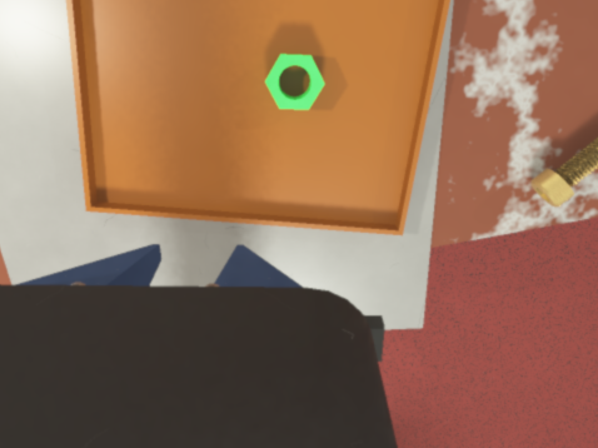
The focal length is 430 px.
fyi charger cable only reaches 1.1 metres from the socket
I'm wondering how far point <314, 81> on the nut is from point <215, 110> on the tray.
0.084 metres

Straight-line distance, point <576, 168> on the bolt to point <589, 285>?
1.388 metres

